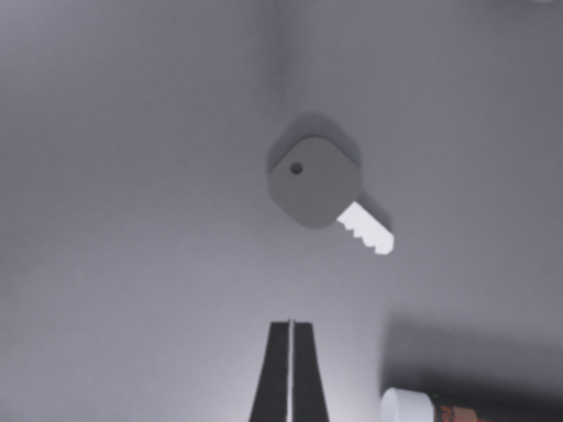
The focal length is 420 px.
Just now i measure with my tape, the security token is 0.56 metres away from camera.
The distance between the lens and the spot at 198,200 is 0.14 metres.
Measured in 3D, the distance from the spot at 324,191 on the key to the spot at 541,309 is 0.09 metres.
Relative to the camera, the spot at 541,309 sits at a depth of 0.149 metres.
